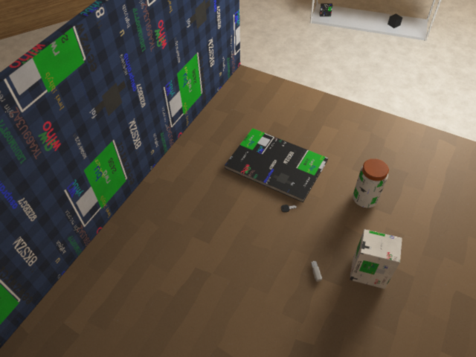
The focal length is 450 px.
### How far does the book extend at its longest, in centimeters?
23.9 cm

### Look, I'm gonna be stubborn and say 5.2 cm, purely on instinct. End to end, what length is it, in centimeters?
23.9 cm

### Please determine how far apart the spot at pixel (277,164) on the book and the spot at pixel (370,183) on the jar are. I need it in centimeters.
26.9 cm

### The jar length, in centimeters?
13.3 cm

